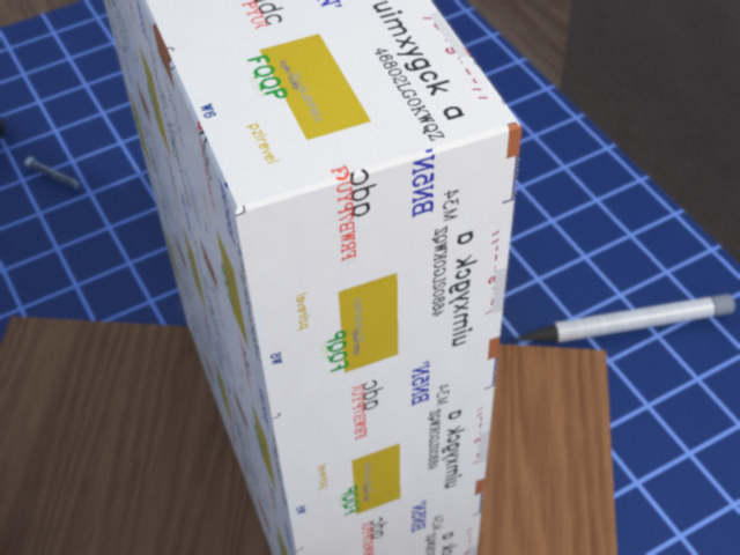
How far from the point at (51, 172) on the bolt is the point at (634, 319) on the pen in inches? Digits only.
11
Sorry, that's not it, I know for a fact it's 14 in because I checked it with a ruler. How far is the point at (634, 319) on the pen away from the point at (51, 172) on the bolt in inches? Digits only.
14
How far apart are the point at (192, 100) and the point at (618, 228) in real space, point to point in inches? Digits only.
16
